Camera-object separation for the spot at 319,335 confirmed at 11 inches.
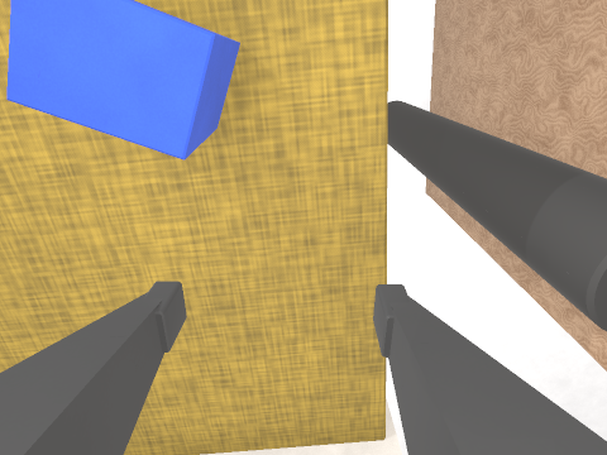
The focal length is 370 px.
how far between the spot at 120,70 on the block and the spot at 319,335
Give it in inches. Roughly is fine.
9 inches.
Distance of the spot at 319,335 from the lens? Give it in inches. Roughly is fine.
11 inches.
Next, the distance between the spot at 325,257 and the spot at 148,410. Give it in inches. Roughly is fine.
8 inches.
